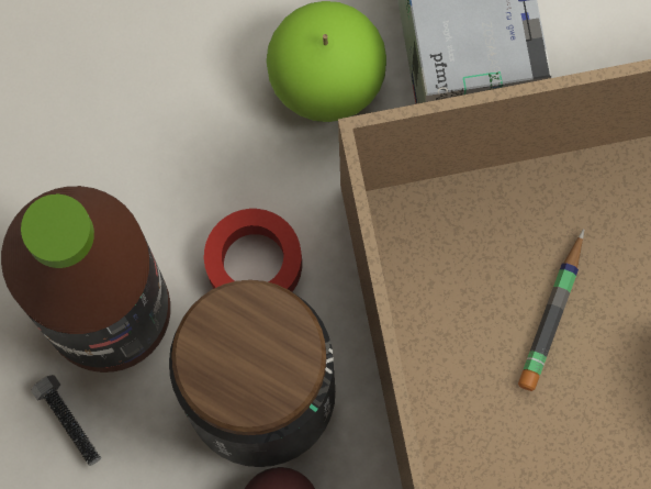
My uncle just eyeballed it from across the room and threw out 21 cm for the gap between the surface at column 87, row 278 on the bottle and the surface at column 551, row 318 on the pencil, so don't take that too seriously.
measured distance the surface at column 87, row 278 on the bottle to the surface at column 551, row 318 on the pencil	25.8 cm
